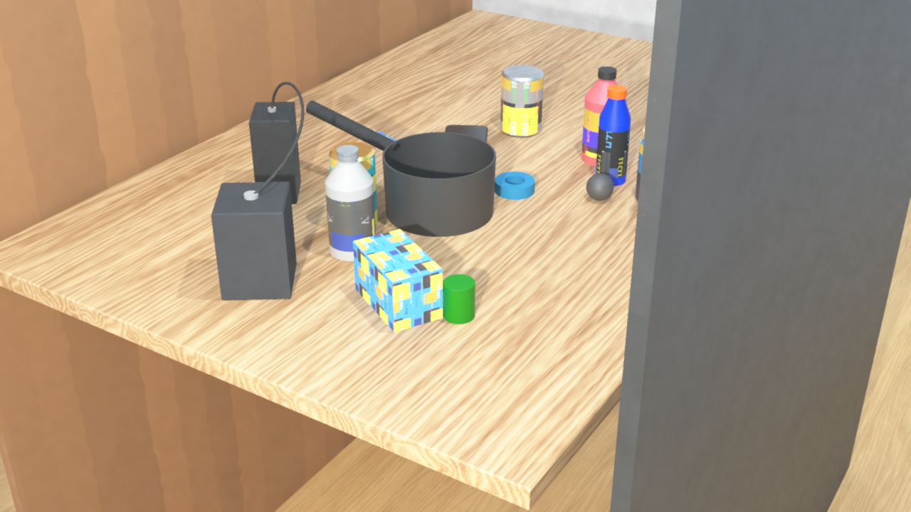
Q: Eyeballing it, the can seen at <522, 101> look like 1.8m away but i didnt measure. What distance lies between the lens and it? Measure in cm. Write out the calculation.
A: Real size: about 7.1 cm
Edge pixels: (501, 100), (542, 101)
Size in the image = sqrt((542 - 501)^2 + (101 - 100)^2) = 41 px
Focal length: about 1100 px
Distance = focal length * real size / size in the image = 1100 * 7.1 / 41 = 190.5 cm
